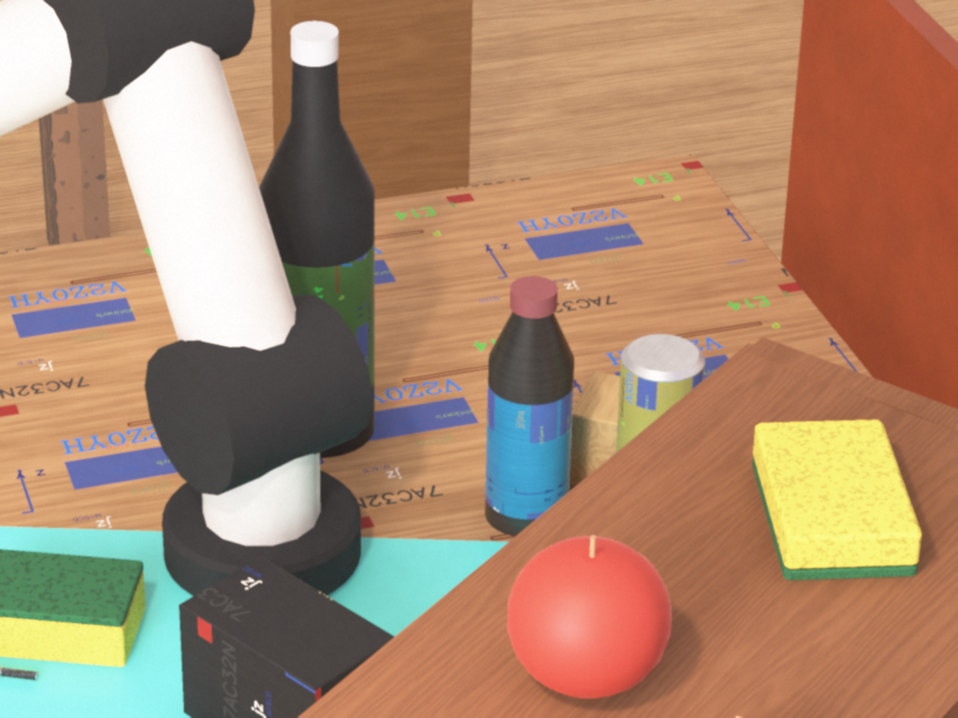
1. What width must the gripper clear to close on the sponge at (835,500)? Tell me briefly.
Something like 0.07 m.
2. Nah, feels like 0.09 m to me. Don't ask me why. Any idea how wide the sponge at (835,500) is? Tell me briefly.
Something like 0.07 m.
